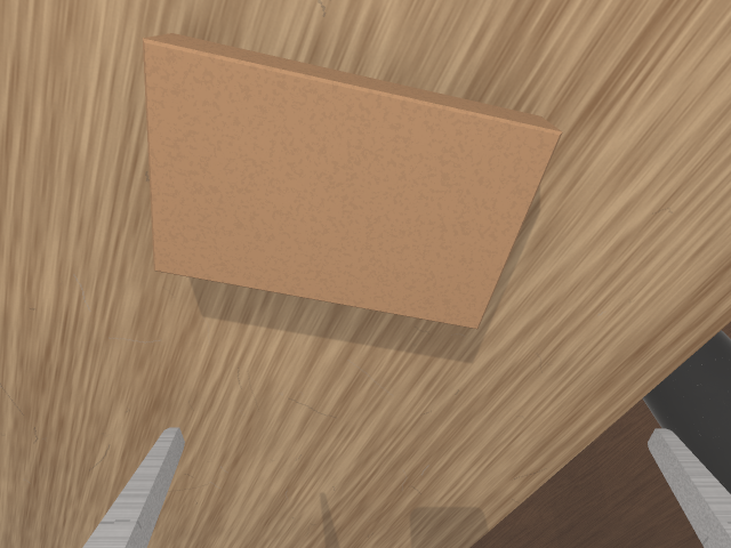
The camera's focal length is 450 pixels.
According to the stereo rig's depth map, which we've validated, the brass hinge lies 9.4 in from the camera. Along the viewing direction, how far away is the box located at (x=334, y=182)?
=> 5.1 in.
